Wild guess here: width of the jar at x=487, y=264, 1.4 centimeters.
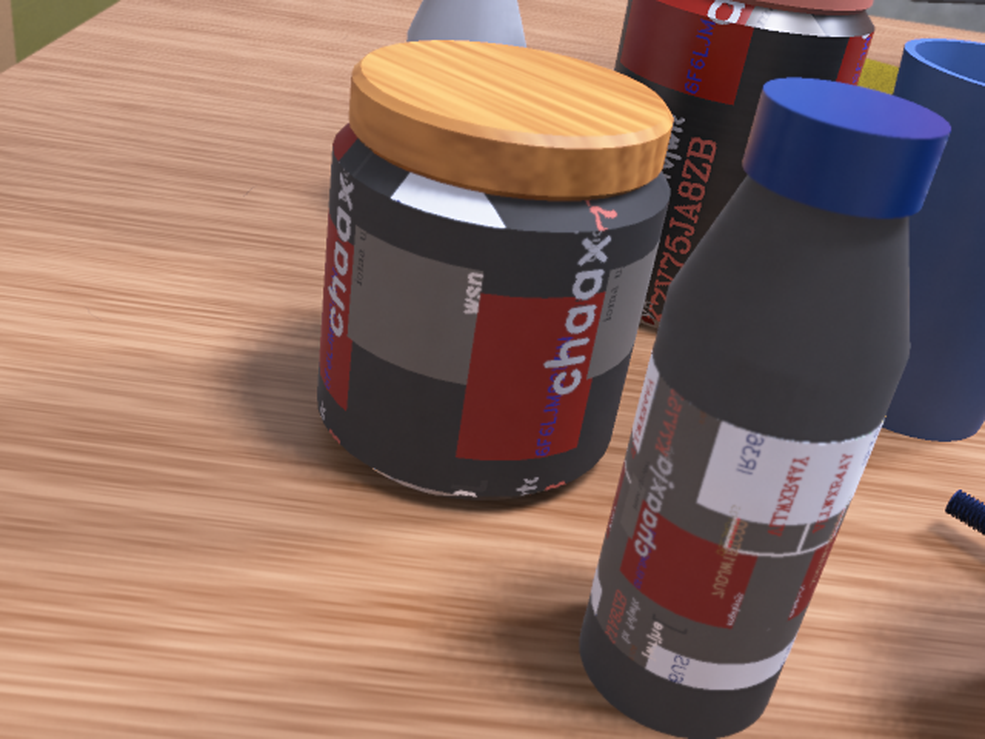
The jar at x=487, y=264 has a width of 8.1 centimeters.
